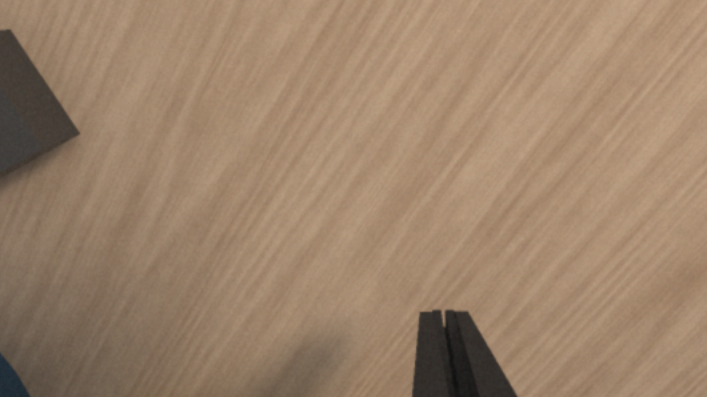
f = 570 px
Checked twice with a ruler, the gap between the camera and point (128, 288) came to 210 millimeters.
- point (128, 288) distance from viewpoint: 210 millimeters
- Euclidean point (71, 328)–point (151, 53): 110 millimeters
